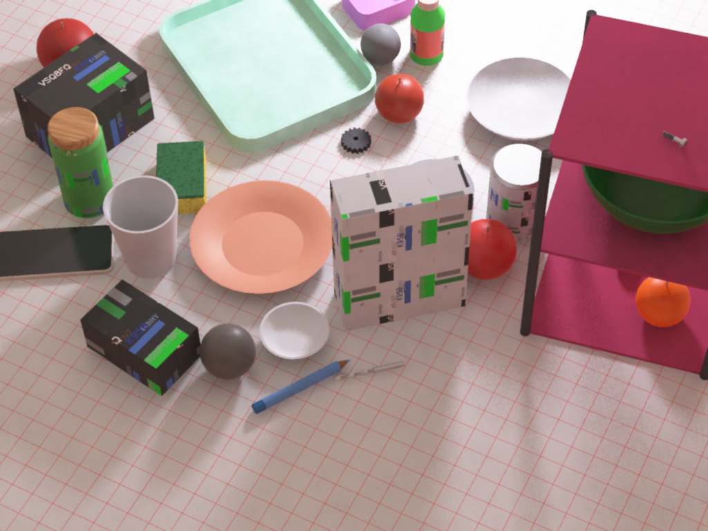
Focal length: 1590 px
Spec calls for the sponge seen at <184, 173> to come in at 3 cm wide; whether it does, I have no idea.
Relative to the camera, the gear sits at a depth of 212 cm.
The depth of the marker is 188 cm.
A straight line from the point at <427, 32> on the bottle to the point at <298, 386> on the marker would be 56 cm long.
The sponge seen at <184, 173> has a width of 6 cm.
